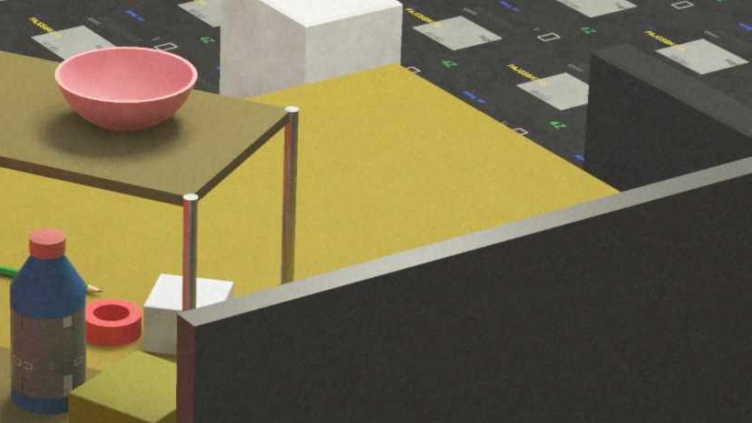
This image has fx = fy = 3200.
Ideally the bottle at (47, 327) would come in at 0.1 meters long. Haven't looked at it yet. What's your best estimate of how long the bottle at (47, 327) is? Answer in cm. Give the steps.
Depth ≈ 259.7 cm
Edge pixels: (48, 228), (48, 414)
Size in pixels = 414 − 228 = 186 px
Real size = depth × size in pixels ÷ focal length = 259.7 × 186 ÷ 3200 = 15.1 cm
